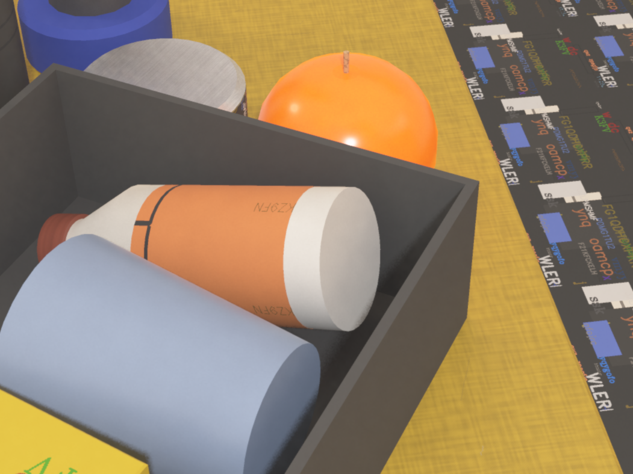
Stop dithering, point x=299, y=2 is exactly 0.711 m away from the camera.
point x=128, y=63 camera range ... 0.606 m.
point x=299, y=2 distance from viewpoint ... 0.711 m.
